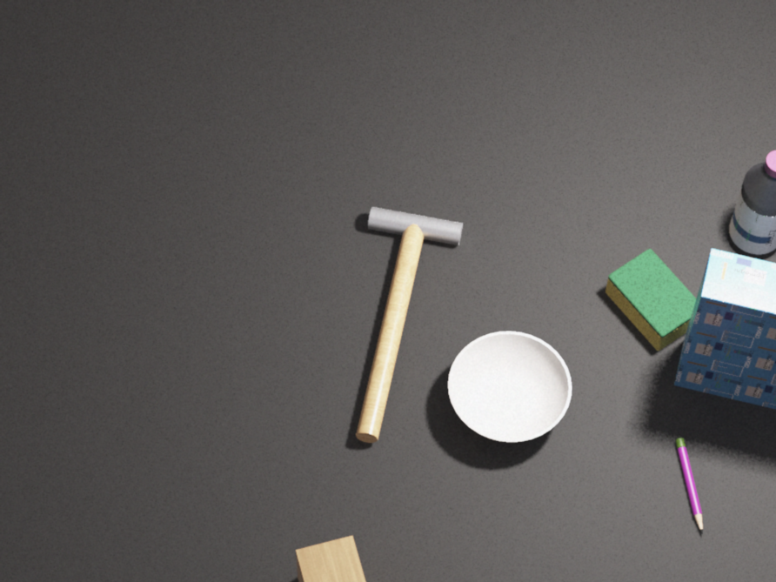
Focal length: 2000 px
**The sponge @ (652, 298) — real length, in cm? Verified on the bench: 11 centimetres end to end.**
11

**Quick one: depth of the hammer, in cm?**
238

